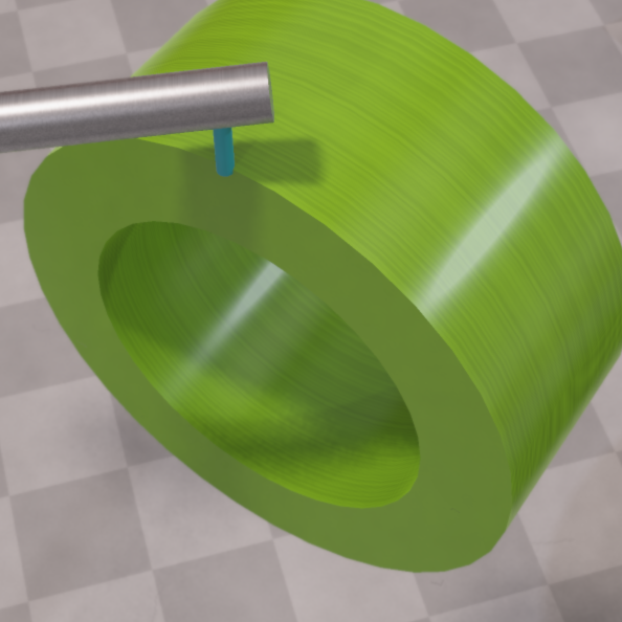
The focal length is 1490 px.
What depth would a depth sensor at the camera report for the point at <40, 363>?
26.7 in
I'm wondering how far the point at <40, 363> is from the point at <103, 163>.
16.6 in
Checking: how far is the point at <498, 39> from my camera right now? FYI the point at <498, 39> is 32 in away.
32 in
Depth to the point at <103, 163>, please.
10.7 in
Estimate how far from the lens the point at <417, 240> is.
9.8 in
